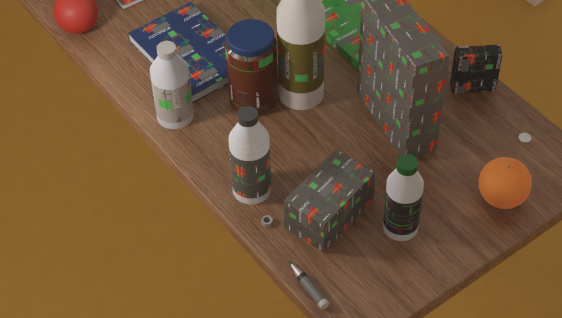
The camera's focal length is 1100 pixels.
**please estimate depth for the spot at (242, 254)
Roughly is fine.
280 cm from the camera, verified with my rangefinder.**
280 cm

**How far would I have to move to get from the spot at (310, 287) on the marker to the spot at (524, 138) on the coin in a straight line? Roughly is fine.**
roughly 46 cm

